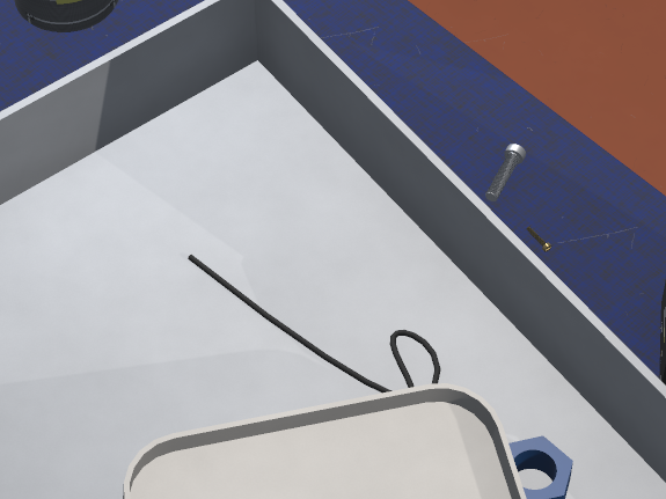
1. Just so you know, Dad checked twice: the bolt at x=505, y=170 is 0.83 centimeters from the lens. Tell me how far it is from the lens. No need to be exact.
I think there's been a mix-up: it looks like 133 centimeters, not 0.83 centimeters.
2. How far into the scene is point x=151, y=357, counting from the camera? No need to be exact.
126 centimeters
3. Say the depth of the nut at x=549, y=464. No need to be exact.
120 centimeters
